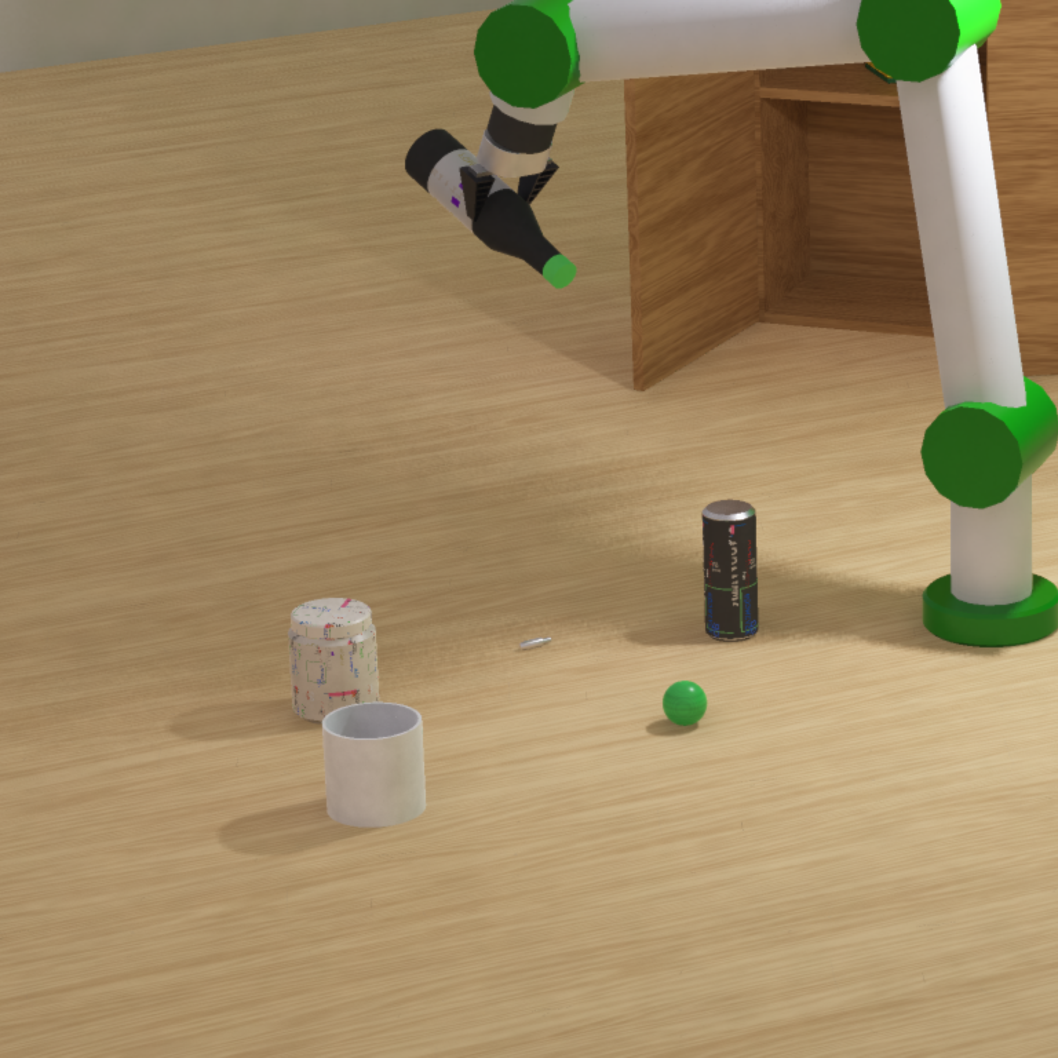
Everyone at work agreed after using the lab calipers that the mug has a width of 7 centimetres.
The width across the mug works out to 7 centimetres.
